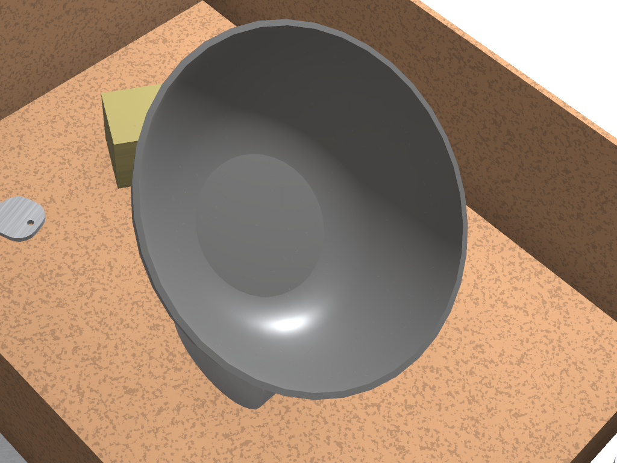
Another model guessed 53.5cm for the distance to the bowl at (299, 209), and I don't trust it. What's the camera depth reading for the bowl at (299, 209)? 54.1cm
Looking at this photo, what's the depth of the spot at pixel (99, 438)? 55.3cm
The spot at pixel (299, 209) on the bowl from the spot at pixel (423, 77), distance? 13.5cm
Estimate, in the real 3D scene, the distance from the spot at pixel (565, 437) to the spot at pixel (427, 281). 12.6cm
